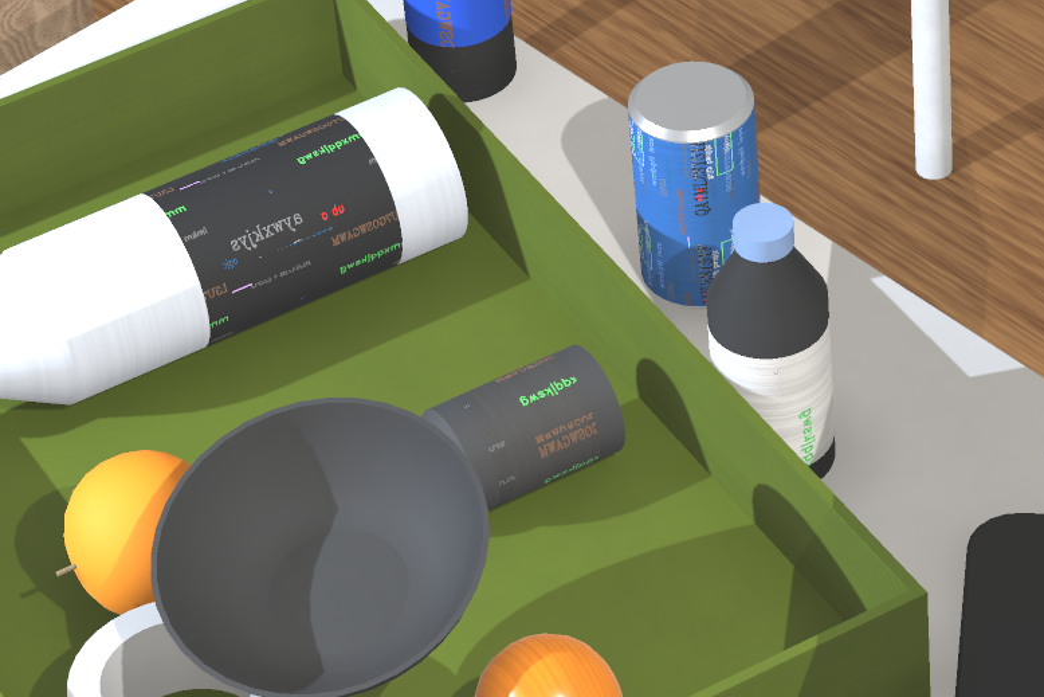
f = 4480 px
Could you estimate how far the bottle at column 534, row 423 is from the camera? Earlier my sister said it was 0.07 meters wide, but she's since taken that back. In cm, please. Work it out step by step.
Physical size ≈ 5.8 cm
Edge pixels: (505, 375), (552, 480)
Size in pixels = sqrt((552 - 505)^2 + (480 - 375)^2) = 115 px
Distance from the camera = focal length * physical size / size in pixels = 4480 * 5.8 / 115 = 225.9 cm
